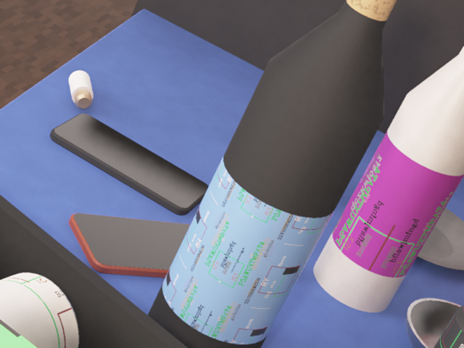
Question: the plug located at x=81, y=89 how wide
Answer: Something like 20 mm.

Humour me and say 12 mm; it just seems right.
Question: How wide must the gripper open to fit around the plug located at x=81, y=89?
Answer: Around 20 mm, I'd say.

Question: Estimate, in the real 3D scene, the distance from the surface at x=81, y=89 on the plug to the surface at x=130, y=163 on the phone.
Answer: Roughly 113 mm in a straight line.

